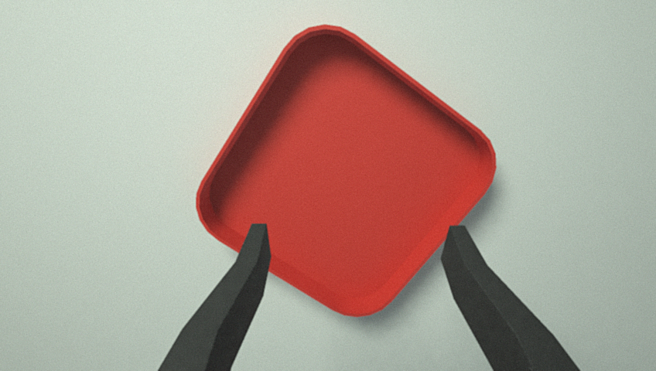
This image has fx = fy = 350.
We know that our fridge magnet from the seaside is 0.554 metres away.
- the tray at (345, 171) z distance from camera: 0.245 metres
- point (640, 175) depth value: 0.247 metres
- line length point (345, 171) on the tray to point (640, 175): 0.208 metres
